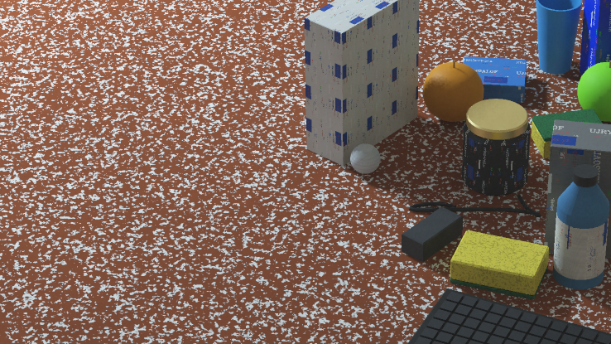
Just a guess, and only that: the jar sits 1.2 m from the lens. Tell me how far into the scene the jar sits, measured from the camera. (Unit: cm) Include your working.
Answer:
Physical size ≈ 8.4 cm
Endpoints: (463, 145), (528, 149)
Size in the image = √((528 − 463)² + (149 − 145)²) = 65 px
Focal length ≈ 1990 px
Depth = focal length × physical size ÷ size in the image = 1990 × 8.4 ÷ 65 = 257.2 cm
